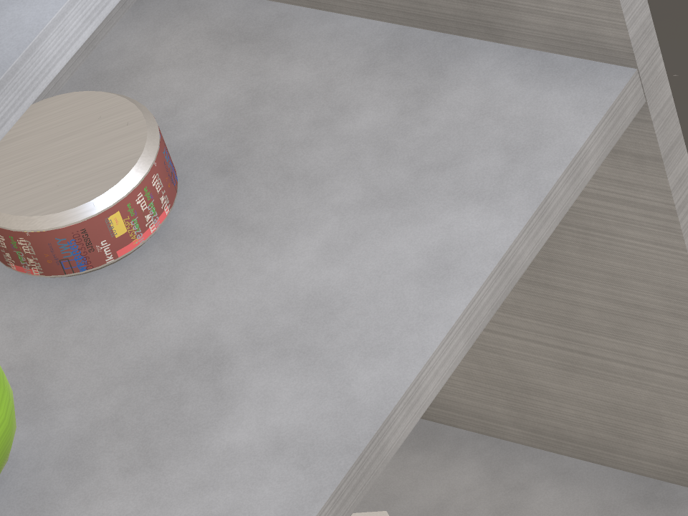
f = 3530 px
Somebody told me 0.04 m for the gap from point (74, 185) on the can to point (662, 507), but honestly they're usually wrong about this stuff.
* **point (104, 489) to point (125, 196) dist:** 0.14 m.
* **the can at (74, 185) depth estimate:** 1.45 m.
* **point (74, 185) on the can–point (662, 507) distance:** 0.36 m.
